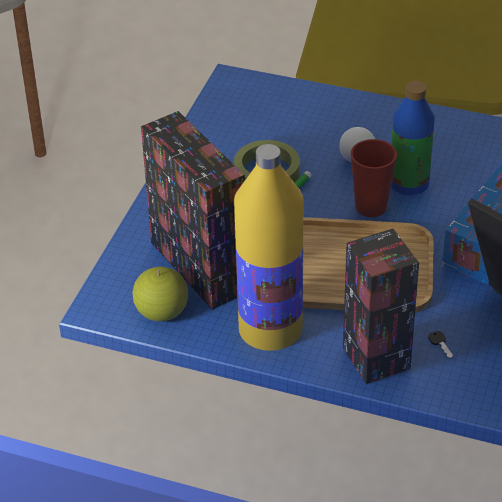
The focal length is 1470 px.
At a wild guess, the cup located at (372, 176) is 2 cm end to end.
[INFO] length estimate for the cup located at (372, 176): 12 cm
